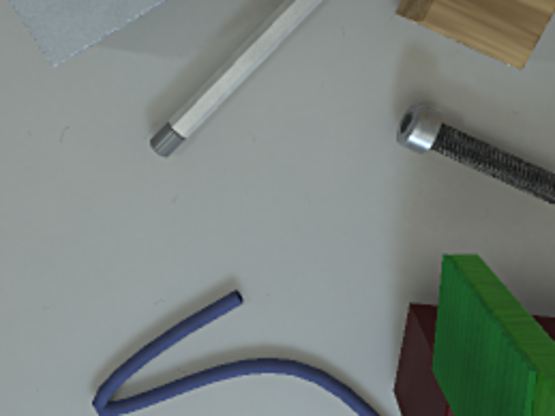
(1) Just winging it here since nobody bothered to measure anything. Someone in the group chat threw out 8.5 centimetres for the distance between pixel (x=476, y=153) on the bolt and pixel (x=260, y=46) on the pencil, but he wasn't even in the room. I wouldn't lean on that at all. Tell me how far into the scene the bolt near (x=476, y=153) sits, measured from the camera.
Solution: 27.6 centimetres
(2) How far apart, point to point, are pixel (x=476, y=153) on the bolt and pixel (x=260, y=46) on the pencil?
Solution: 9.5 centimetres
